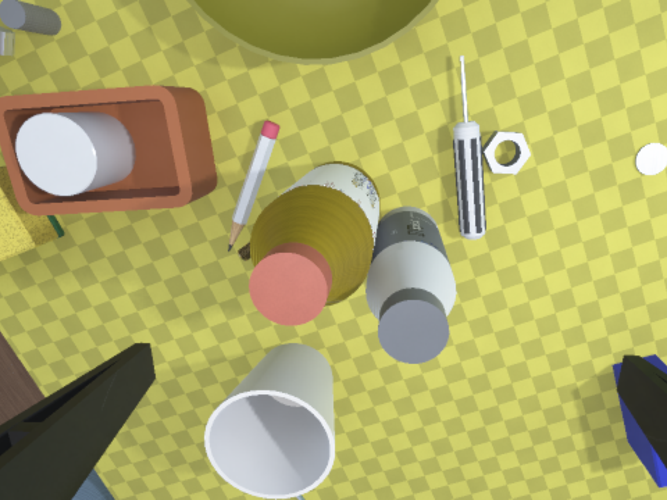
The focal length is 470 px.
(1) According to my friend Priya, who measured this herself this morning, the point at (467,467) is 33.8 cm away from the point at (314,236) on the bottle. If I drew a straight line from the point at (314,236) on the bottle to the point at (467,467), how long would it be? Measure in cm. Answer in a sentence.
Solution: Taking depth into account, the point at (314,236) on the bottle and the point at (467,467) are 33.8 cm apart.
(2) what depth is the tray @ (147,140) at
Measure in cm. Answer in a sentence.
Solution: The distance between the lens and the tray @ (147,140) is 38.4 cm.
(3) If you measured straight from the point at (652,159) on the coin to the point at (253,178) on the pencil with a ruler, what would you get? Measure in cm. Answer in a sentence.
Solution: The vector from the point at (652,159) on the coin to the point at (253,178) on the pencil has a length of 30.8 cm.
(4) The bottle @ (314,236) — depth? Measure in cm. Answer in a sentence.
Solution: The depth of the bottle @ (314,236) is 22.8 cm.
